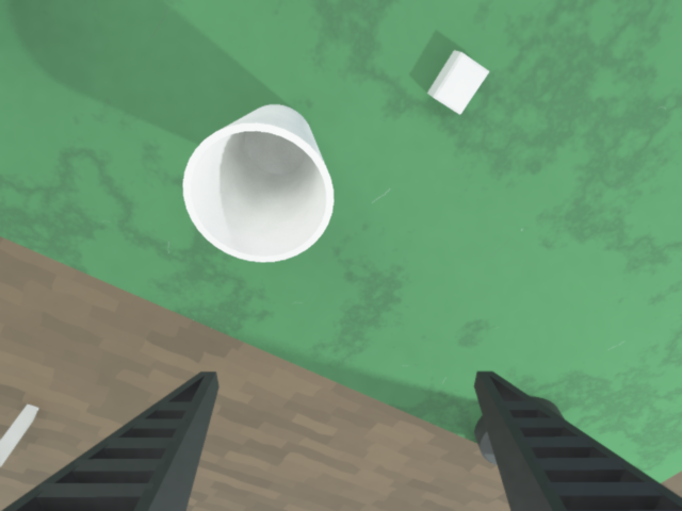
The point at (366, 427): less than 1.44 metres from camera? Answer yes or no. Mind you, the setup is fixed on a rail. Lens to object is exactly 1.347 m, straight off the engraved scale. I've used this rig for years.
yes
